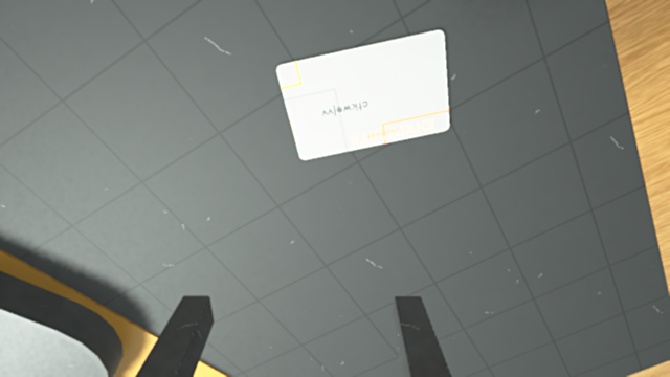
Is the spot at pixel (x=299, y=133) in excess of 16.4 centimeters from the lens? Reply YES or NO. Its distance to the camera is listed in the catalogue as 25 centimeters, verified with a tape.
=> YES
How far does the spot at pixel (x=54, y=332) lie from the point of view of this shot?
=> That's 28.2 centimeters.
